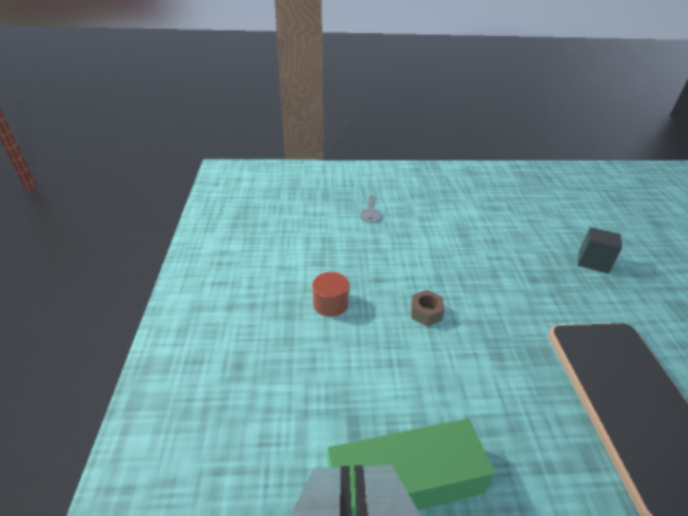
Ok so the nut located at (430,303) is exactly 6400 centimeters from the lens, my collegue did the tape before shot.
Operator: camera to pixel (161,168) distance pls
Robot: Approx. 238 centimeters
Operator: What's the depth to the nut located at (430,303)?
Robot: 6400 centimeters can't be right. It looks like about 38.7 centimeters.
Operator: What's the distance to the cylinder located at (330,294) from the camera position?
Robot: Approx. 36.6 centimeters
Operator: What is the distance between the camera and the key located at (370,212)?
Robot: Approx. 49 centimeters
